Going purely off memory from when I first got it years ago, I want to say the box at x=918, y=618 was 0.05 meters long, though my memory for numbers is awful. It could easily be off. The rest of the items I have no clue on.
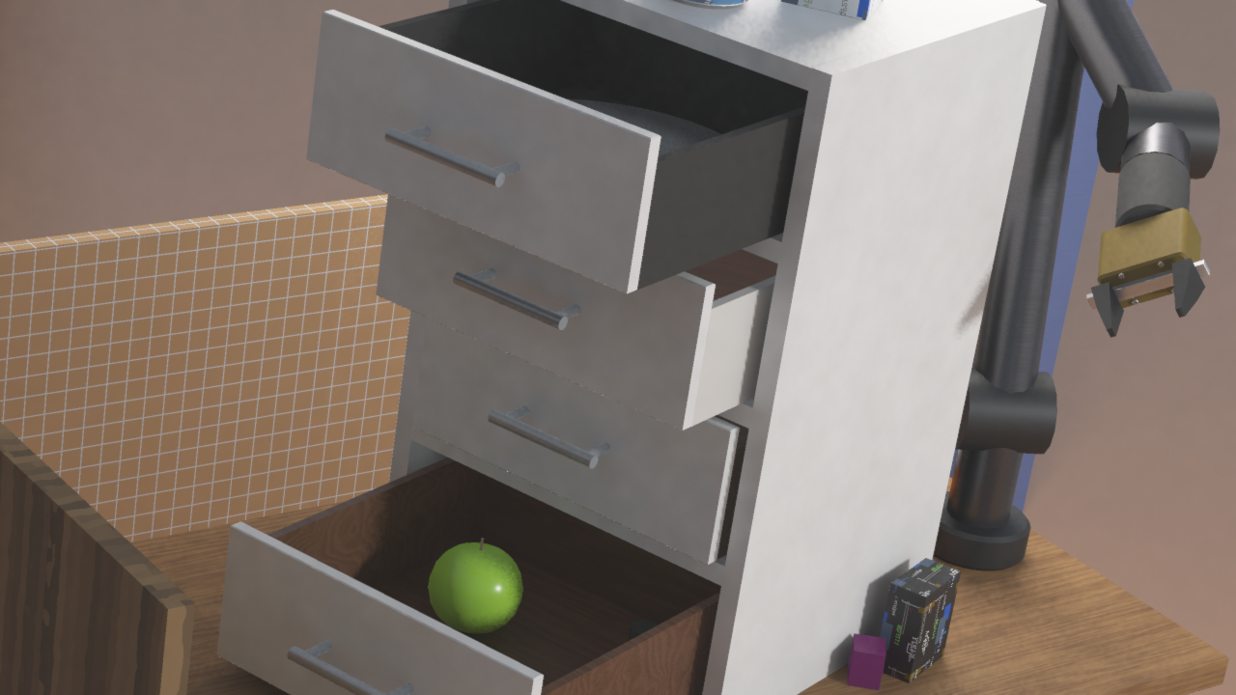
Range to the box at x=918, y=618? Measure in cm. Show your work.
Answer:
Actual size ≈ 10.6 cm
Opposite edges: (903, 681), (929, 559)
Apparent size = √((929 − 903)² + (681 − 559)²) = 125 px
Focal length ≈ 3080 px
Distance from the camera = focal length × actual size / apparent size = 3080 × 10.6 / 125 = 261.2 cm
